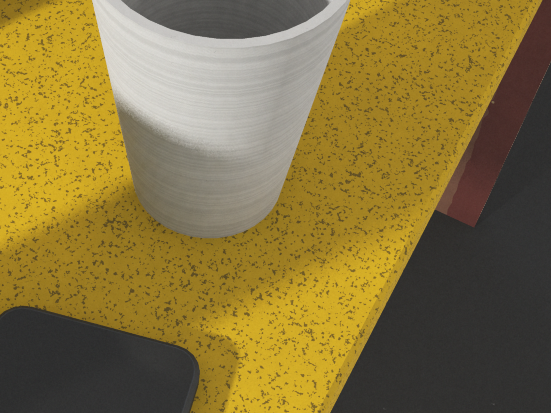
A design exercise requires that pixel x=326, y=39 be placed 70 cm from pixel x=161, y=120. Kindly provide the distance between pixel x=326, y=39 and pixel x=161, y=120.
5.4 cm
